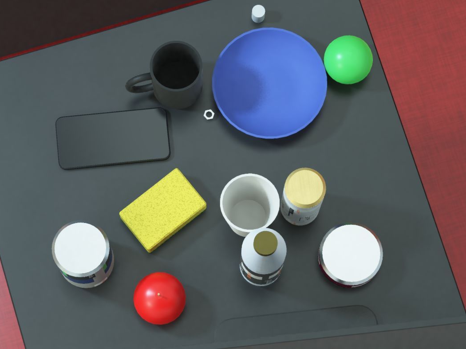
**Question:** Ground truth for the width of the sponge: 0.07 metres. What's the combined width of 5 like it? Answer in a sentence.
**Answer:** That comes to 0.35 metres.

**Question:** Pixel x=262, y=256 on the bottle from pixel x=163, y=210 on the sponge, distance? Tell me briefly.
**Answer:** Straight line: 0.2 metres.

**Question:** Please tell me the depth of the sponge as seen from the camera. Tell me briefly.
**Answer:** 2.14 metres.

